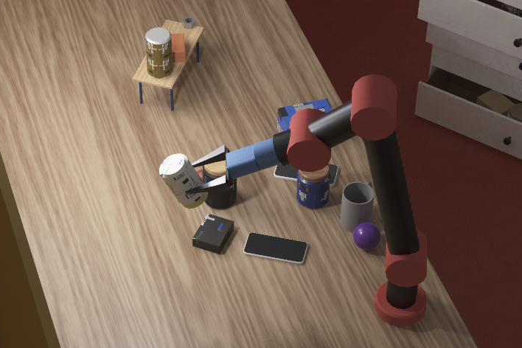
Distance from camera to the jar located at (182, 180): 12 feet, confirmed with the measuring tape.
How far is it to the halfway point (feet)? 6
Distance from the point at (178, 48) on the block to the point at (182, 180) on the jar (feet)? 3
